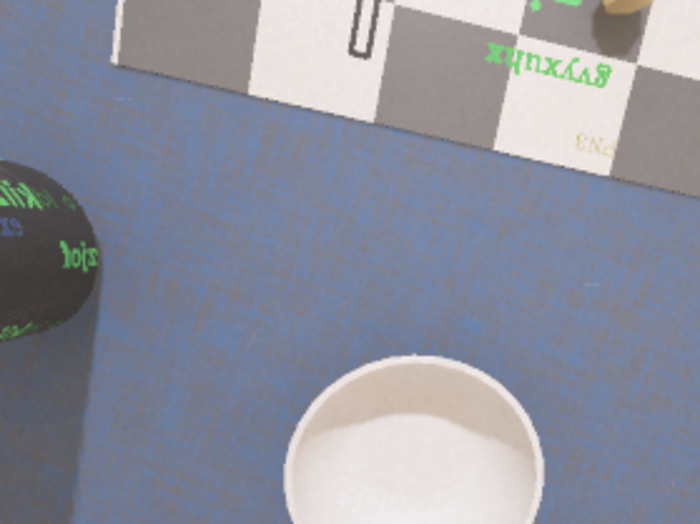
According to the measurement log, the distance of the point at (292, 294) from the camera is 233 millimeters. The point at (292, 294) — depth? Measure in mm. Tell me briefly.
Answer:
Depth: 233 millimeters.
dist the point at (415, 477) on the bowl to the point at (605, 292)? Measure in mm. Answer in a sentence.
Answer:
I get 128 millimeters.
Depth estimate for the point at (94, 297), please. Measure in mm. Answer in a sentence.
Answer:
That's 242 millimeters.
